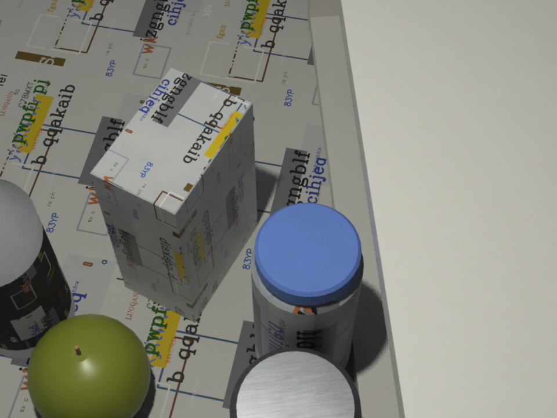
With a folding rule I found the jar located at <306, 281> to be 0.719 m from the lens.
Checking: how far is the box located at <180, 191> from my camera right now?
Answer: 0.756 m.
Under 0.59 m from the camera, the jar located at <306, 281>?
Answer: No.
